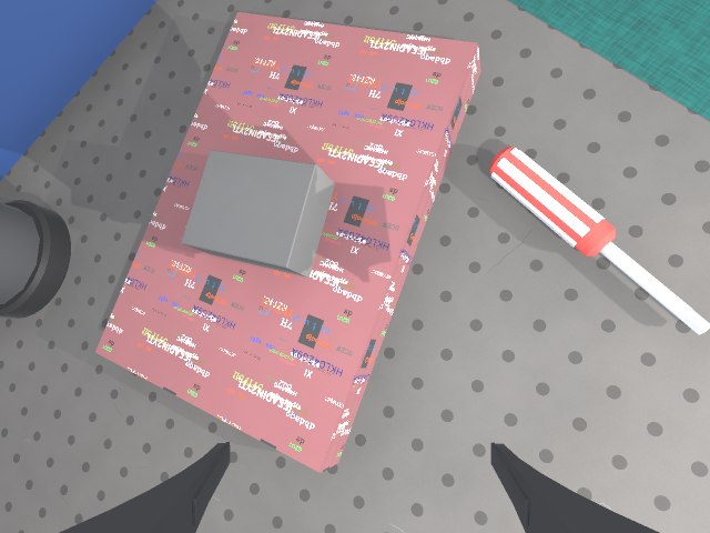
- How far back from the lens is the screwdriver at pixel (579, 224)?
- Roughly 8.7 in
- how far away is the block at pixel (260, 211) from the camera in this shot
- Roughly 9.4 in
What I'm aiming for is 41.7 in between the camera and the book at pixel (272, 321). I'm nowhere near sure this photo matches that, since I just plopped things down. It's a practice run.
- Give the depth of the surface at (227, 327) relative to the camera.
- Roughly 10.4 in
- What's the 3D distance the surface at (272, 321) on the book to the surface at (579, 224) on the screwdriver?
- Roughly 6.6 in
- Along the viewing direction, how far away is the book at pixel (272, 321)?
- Roughly 10 in
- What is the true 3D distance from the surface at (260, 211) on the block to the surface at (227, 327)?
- Roughly 2.8 in
